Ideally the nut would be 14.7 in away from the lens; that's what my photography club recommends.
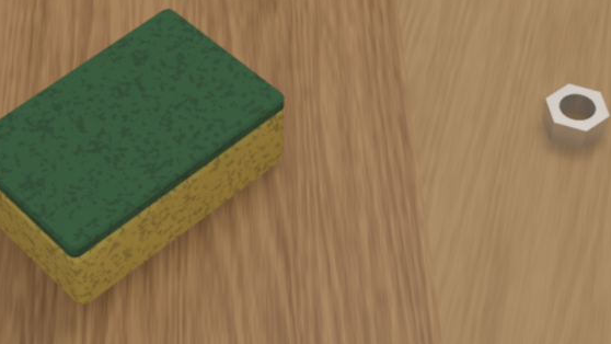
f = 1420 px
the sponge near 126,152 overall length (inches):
3.9
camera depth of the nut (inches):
20
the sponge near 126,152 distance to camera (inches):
18.6
